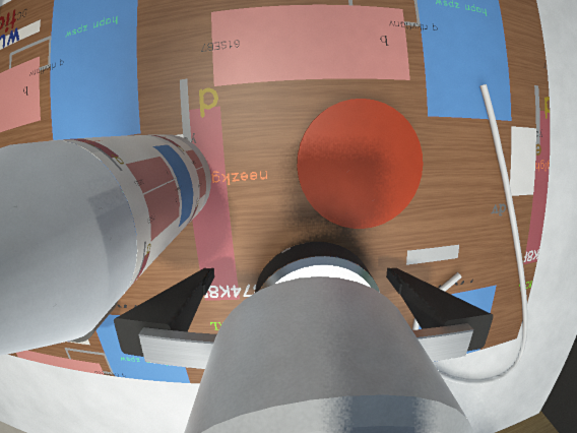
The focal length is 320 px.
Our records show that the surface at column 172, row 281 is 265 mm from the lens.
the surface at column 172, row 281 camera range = 265 mm.
